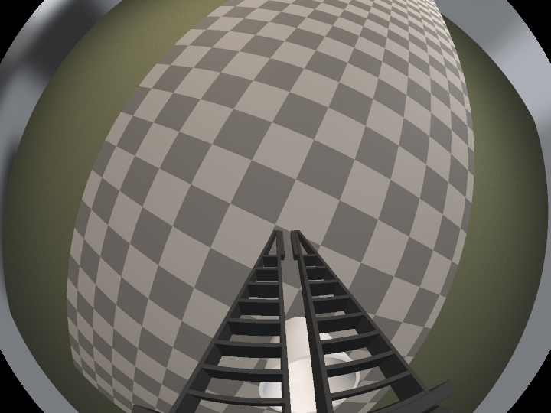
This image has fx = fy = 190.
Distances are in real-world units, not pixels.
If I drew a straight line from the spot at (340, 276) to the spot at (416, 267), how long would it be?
0.1 metres

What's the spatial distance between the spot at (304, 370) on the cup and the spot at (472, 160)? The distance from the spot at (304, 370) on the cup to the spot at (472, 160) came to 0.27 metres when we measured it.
0.27 metres

